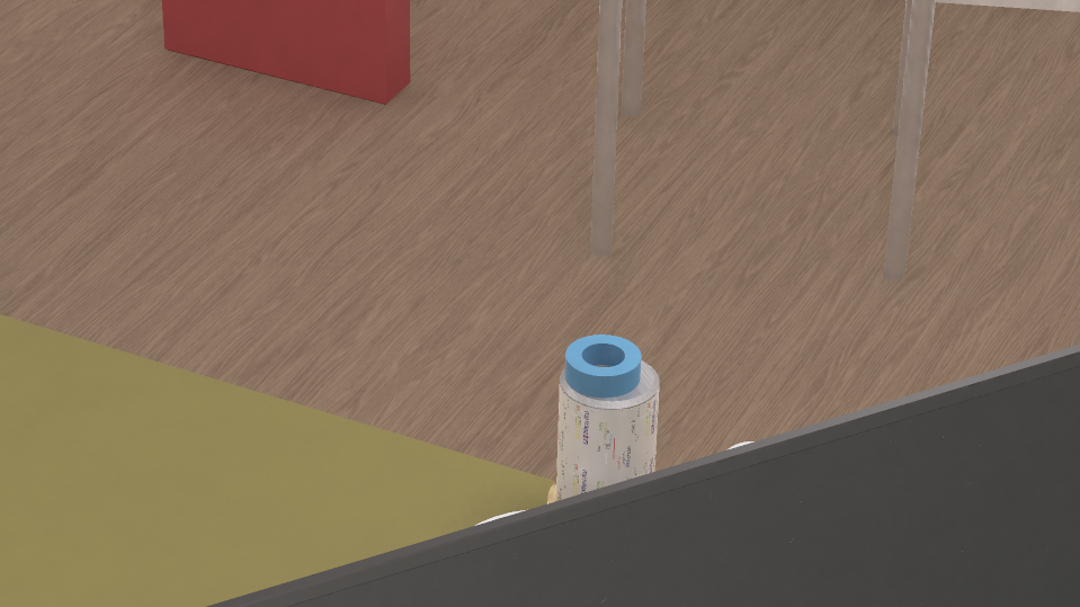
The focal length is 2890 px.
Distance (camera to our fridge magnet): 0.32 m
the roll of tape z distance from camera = 2.11 m
